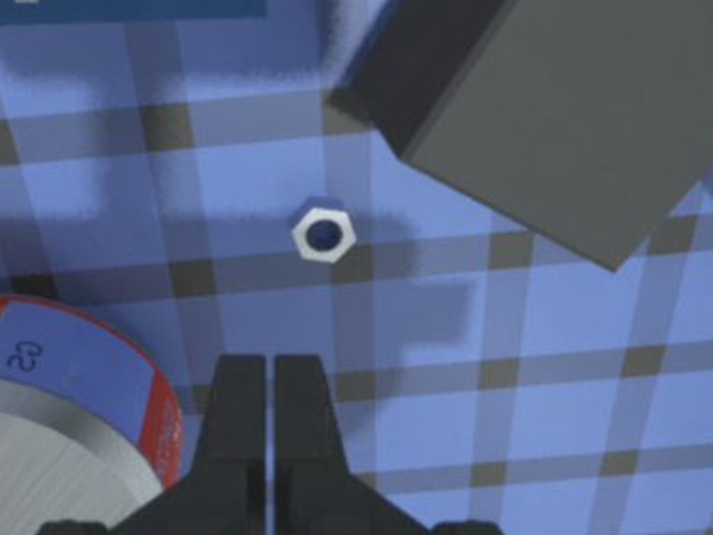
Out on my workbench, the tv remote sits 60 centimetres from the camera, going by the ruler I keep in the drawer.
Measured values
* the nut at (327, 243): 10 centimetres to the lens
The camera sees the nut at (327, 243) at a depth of 10 centimetres.
